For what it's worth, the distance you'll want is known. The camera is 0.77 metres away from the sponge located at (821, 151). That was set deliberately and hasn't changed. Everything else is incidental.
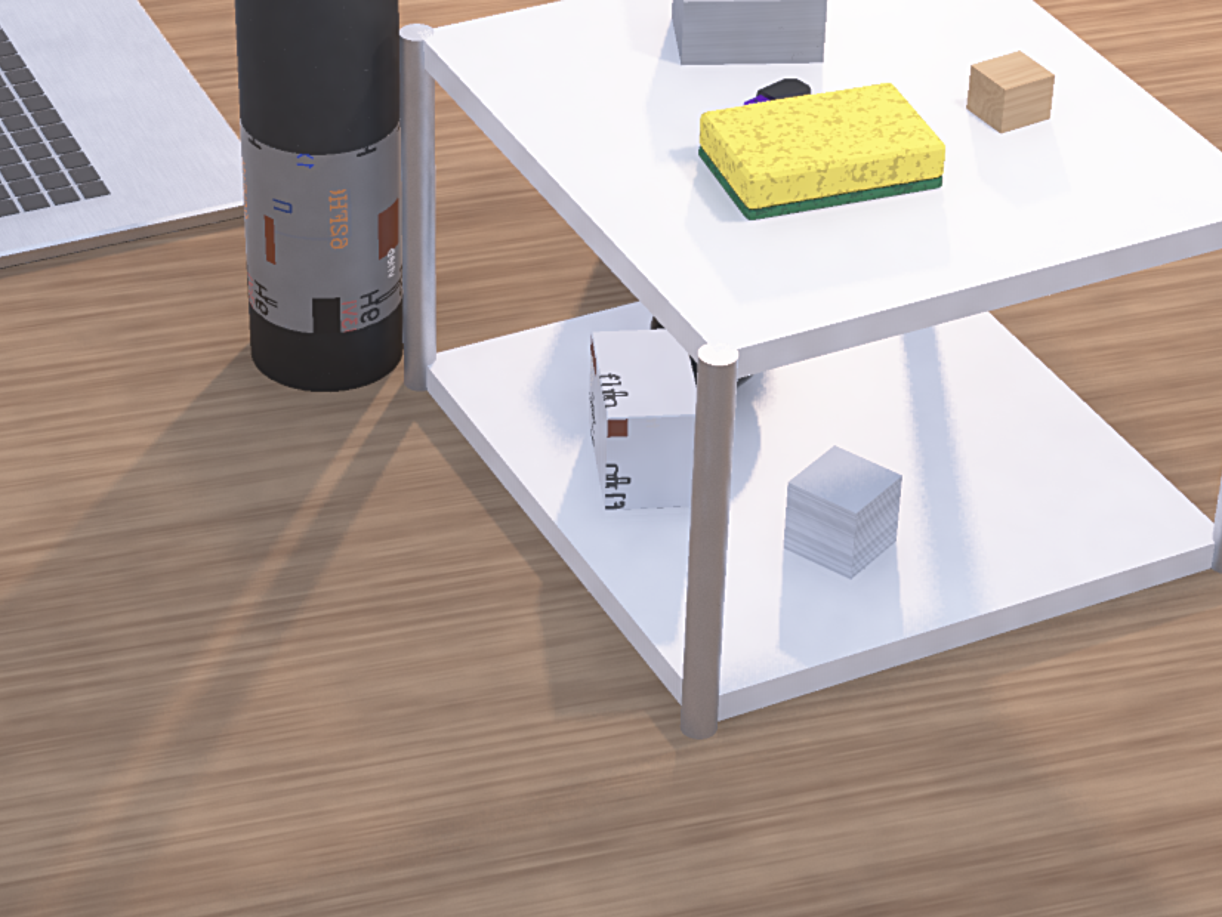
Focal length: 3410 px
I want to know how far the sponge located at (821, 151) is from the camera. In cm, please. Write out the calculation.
Depth = 77.0 cm (your figure)
So the depth is 77.0 cm.
